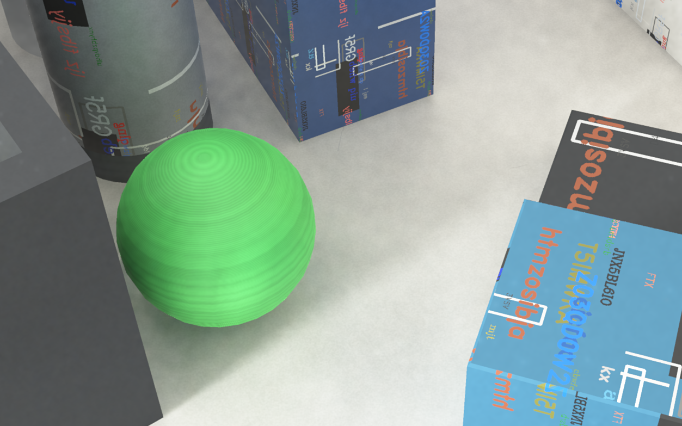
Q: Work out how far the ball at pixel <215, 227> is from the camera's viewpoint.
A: 0.361 m
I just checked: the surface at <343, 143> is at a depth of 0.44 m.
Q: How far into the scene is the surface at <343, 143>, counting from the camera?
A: 0.44 m
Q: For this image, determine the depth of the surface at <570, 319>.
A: 0.296 m
